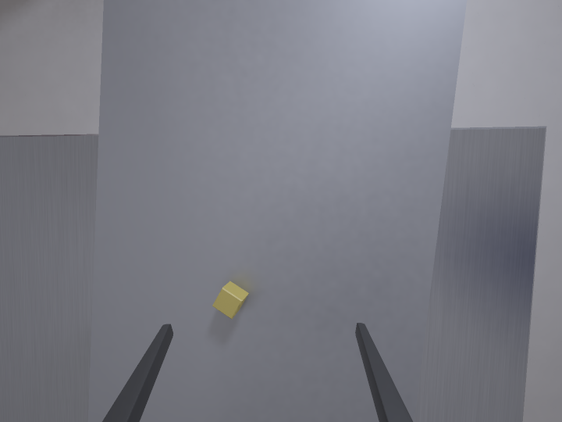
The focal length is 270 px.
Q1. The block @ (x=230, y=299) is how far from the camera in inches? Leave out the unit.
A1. 9.7

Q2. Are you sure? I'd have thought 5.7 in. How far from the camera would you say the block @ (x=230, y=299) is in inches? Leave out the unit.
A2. 9.7

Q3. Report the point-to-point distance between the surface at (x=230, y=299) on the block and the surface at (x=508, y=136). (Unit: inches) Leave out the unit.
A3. 10.5

